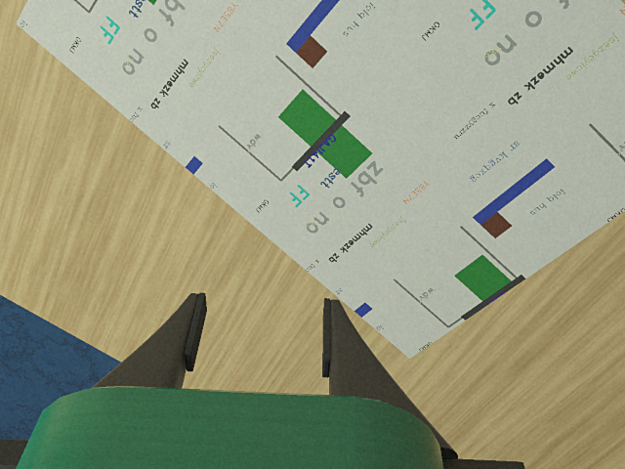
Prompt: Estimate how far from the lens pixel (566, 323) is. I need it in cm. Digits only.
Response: 34.6

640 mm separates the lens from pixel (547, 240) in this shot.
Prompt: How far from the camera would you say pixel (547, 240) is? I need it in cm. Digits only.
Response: 64

